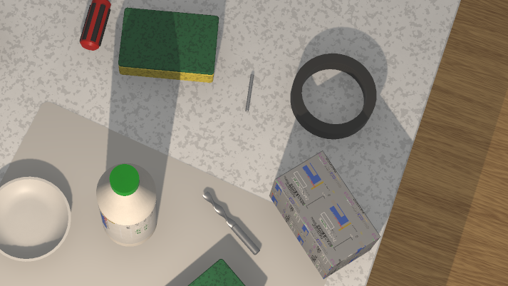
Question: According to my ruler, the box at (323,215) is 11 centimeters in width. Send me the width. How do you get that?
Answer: Actual size = 11.0 cm (your figure)
There's nothing to calculate: the width is 11.0 cm.
